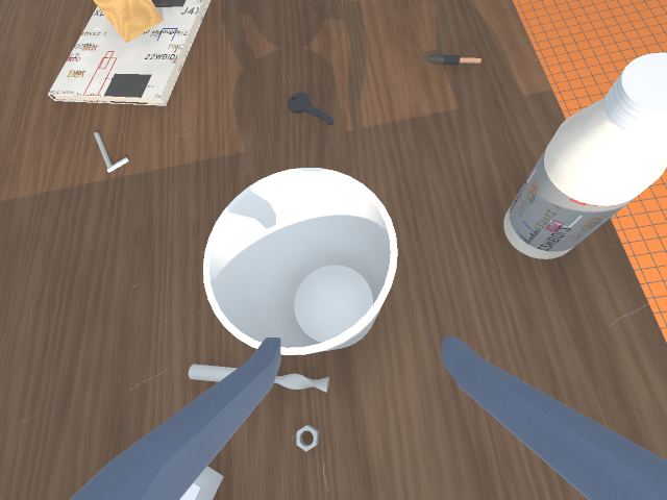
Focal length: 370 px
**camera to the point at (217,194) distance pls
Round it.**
0.31m

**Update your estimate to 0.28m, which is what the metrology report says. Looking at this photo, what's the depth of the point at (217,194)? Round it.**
0.28m

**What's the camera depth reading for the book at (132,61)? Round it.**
0.34m

